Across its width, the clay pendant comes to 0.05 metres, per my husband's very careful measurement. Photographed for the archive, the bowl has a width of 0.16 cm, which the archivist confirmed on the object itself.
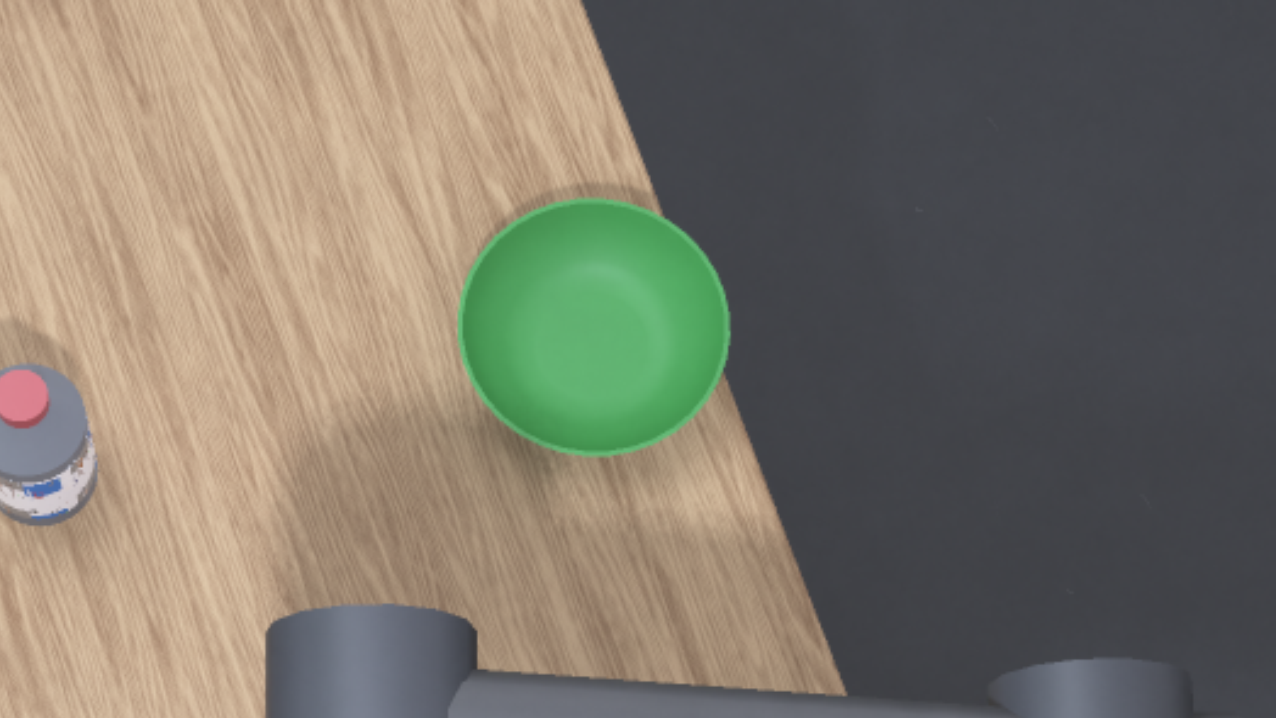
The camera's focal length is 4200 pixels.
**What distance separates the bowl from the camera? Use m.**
2.48 metres

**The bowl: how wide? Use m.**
Roughly 0.16 metres. The 0.16 cm figure must have the wrong number or unit.

